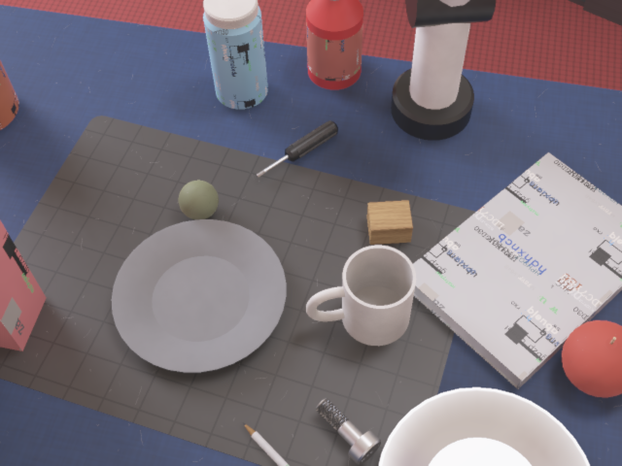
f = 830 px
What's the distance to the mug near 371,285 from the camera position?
~0.852 m
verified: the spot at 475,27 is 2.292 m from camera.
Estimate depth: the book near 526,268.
~0.862 m
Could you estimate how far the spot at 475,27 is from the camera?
2.292 m
